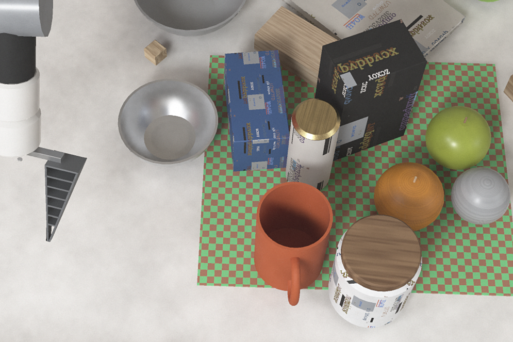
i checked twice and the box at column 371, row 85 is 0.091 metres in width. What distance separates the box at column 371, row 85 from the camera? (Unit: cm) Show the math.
True size = 9.1 cm, as given
Endpoints: (330, 102), (424, 70)
Size in pixels = √((424 − 330)² + (102 − 70)²) = 99 px
Focal length ≈ 950 px
Depth = focal length × true size / size in pixels = 950 × 9.1 / 99 = 87.3 cm
